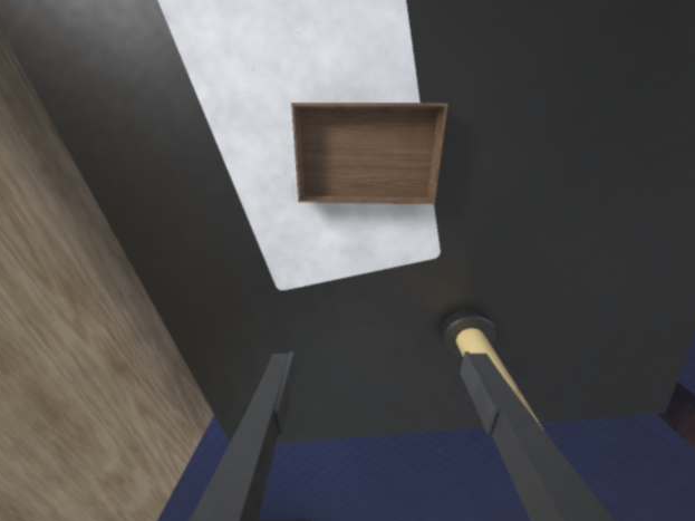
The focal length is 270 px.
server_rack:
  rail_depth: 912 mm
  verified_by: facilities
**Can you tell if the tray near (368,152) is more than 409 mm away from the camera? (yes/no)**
No.

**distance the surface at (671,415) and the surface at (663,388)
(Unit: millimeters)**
1122 mm.

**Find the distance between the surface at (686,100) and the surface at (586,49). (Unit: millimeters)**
143 mm.

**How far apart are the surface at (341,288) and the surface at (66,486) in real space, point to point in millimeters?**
500 mm.

